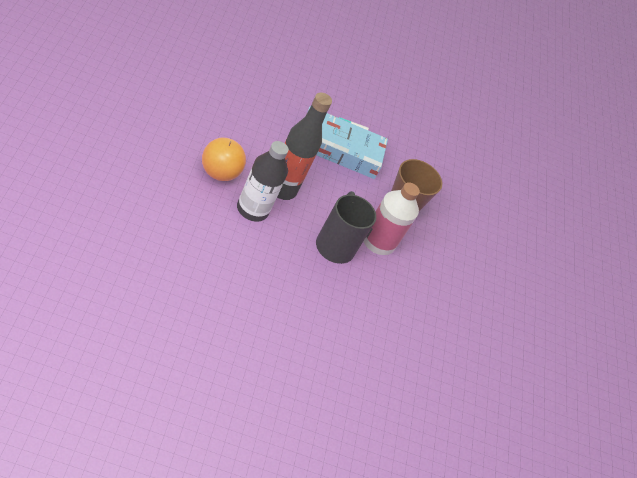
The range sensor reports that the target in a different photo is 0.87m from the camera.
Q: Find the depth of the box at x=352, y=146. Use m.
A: 1.72
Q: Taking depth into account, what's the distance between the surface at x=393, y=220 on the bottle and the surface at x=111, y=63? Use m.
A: 0.63
